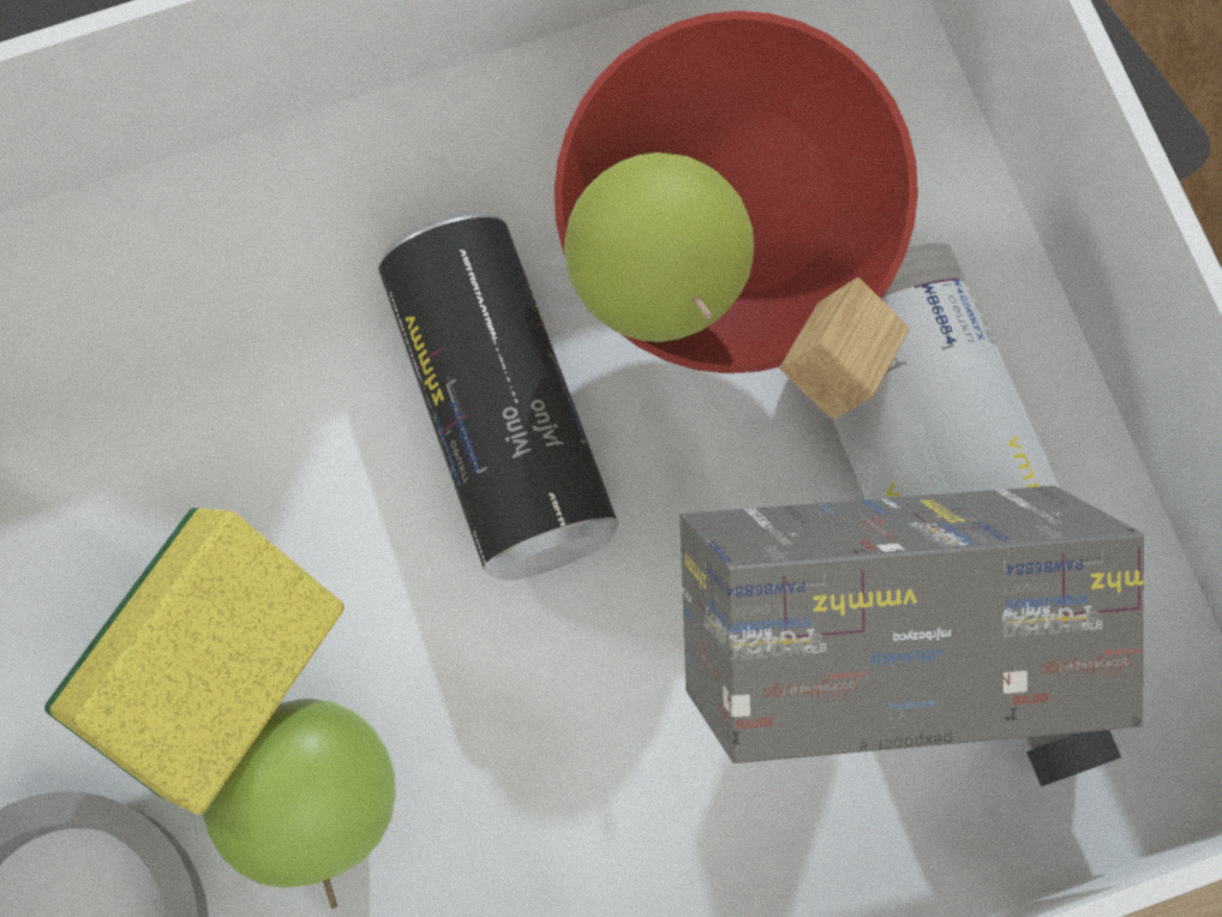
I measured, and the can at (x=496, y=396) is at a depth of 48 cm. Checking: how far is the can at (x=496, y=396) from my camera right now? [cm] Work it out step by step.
Depth ≈ 48.0 cm (as stated)
So the depth is 48.0 cm.
